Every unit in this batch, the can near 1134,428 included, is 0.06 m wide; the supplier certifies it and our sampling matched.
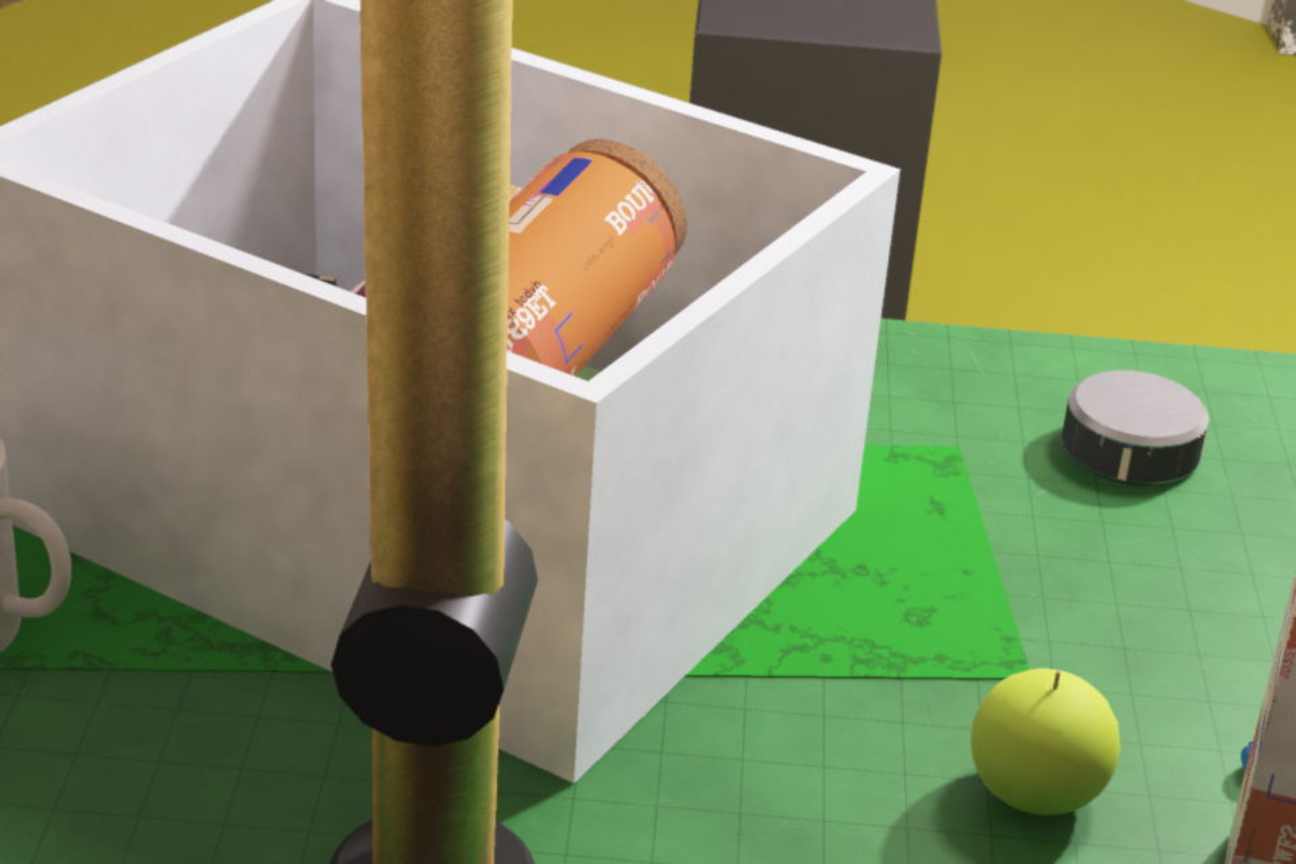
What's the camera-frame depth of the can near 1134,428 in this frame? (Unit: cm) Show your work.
Real size: about 6.0 cm (from the question)
Edge pixels: (1065, 414), (1204, 441)
Size in the image = sqrt((1204 - 1065)^2 + (441 - 414)^2) = 142 px
Focal length: about 2430 px
Depth = focal length * real size / size in the image = 2430 * 6.0 / 142 = 102.7 cm
